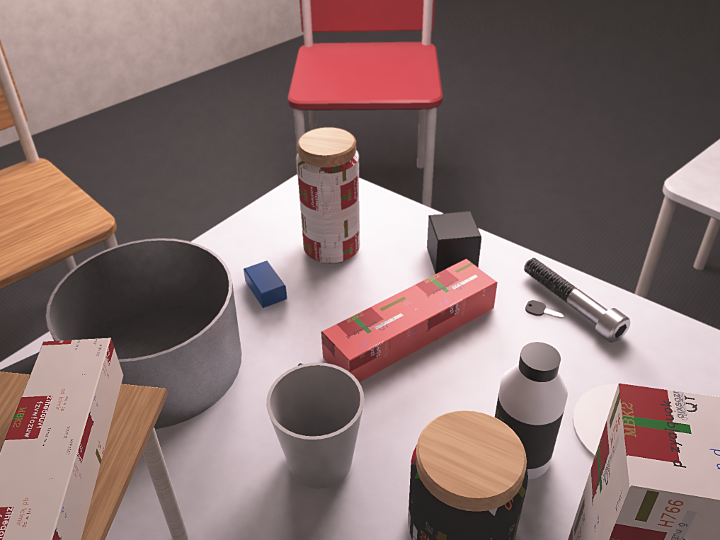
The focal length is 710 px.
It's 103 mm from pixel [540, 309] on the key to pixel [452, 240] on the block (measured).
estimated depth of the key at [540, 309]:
660 mm
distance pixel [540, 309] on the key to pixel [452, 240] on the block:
103 mm
